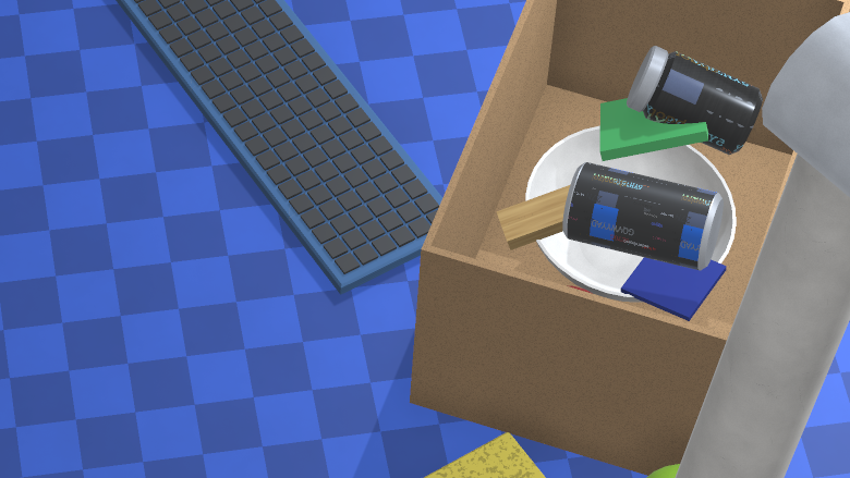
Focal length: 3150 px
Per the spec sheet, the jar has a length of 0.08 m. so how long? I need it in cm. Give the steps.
True span = 8.0 cm (given)
No estimate is needed, so the answer is 8.0 cm.
